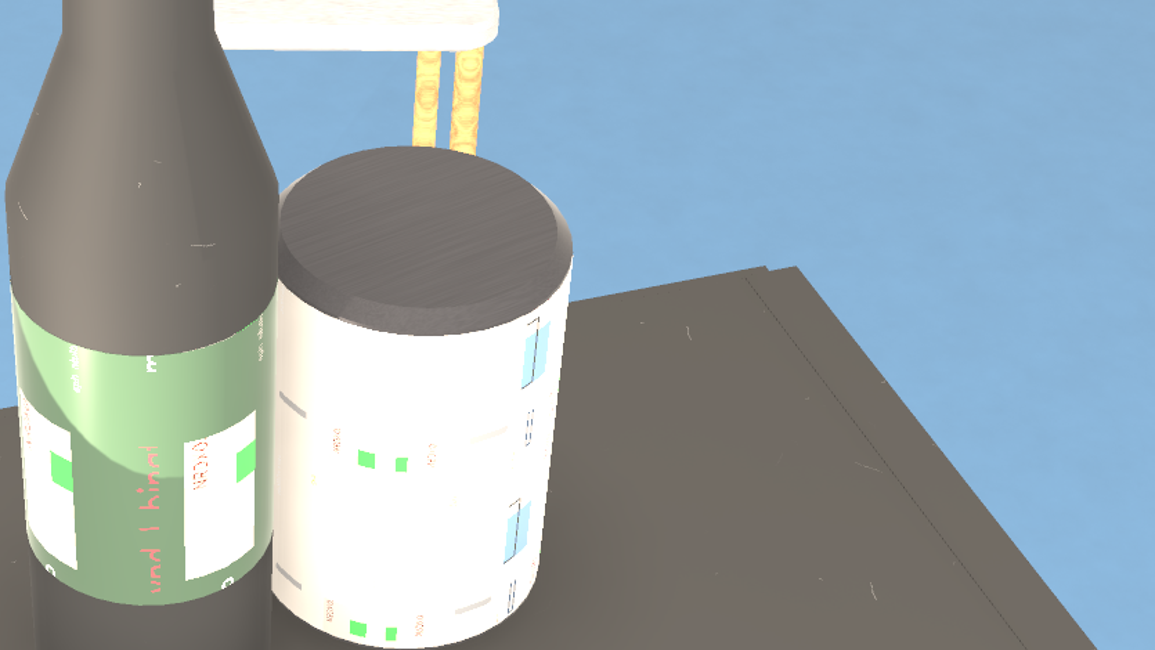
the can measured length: 0.13 metres
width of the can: 0.07 metres
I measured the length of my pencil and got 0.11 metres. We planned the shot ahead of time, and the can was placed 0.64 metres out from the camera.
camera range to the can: 0.64 metres
